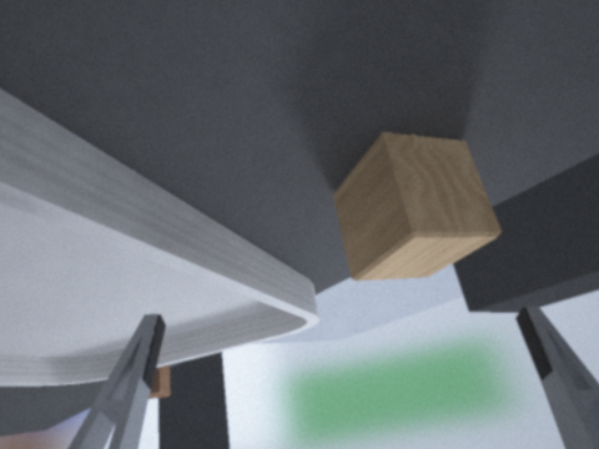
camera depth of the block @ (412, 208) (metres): 0.105
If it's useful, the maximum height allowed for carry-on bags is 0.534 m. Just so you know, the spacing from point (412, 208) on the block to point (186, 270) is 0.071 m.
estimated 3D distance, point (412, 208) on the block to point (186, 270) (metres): 0.071
